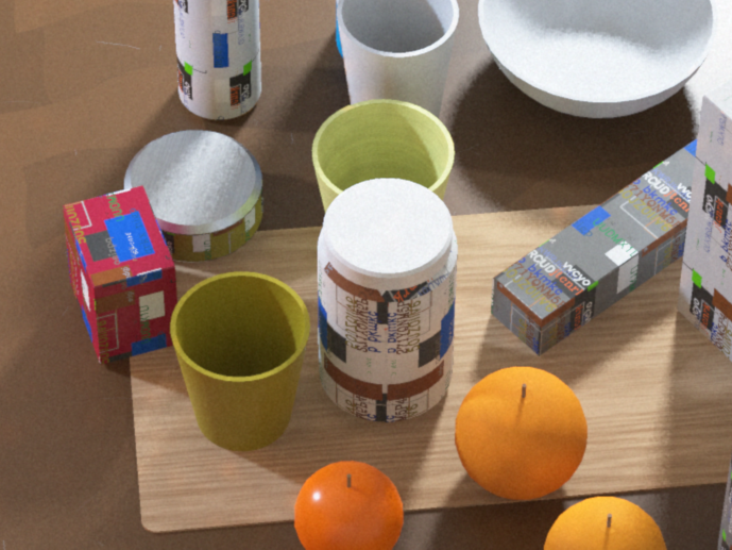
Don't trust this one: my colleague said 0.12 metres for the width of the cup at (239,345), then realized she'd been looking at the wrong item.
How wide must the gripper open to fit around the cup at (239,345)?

I'd say 0.08 metres.

